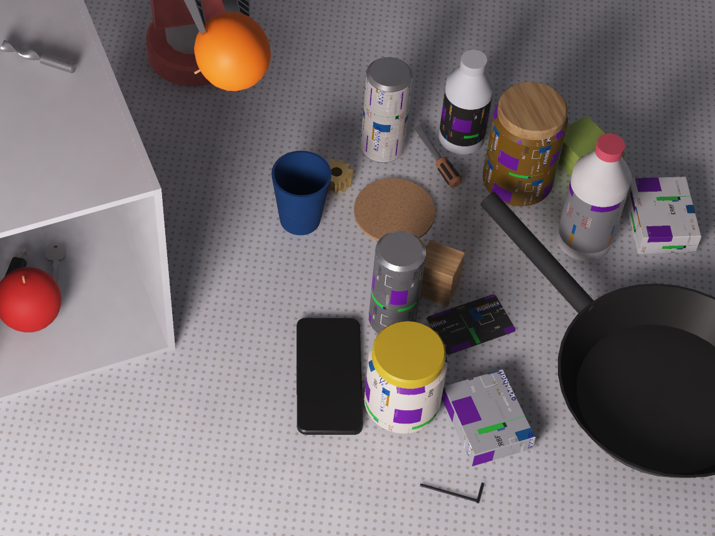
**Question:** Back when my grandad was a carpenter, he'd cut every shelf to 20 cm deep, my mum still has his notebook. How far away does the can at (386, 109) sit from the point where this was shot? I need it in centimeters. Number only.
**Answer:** 176

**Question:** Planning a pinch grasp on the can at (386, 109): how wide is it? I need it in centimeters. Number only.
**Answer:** 5

